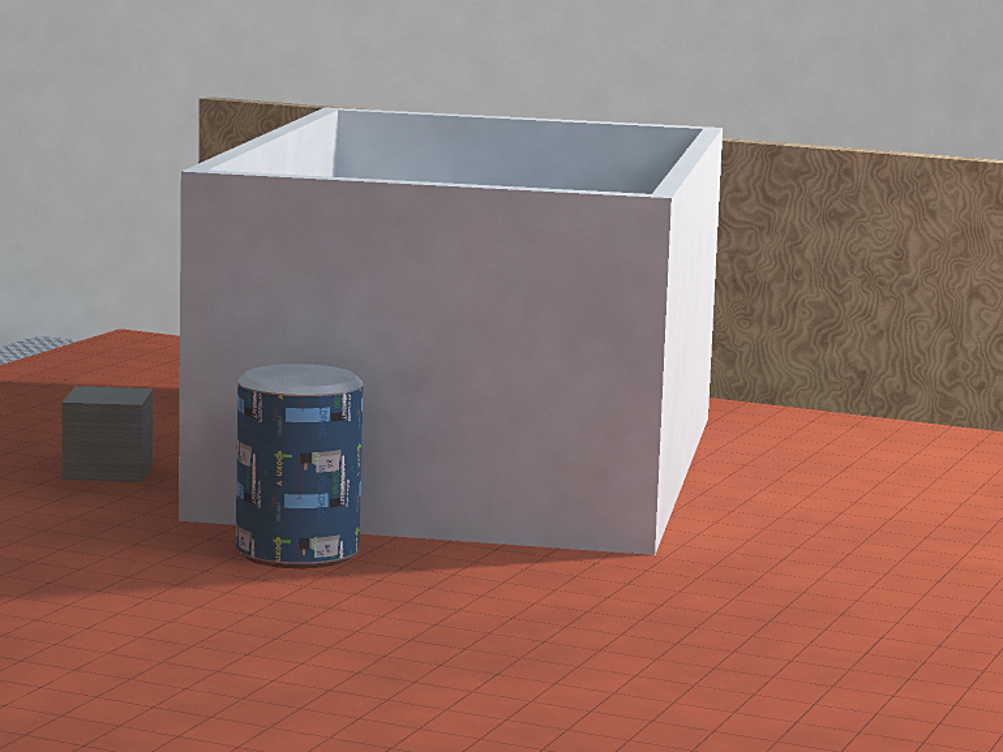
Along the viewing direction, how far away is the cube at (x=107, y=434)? The camera is 1.78 m from the cube at (x=107, y=434).
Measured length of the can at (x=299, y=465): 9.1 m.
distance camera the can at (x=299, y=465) Around 1.58 m.
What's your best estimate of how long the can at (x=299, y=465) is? That 9.1 m doesn't fit this picture. I'd estimate 0.12 m.
